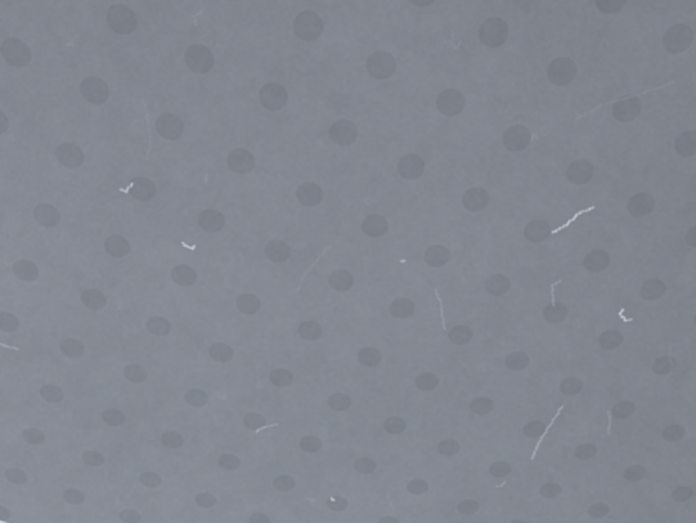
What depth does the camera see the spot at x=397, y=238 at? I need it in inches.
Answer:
About 8.8 in
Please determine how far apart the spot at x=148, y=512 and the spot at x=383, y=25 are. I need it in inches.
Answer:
About 6.9 in
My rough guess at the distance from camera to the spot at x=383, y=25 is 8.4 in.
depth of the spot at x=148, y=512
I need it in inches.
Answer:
About 10.9 in
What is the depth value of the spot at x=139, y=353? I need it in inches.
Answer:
About 9.6 in
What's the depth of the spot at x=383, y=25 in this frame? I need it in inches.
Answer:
About 7.7 in
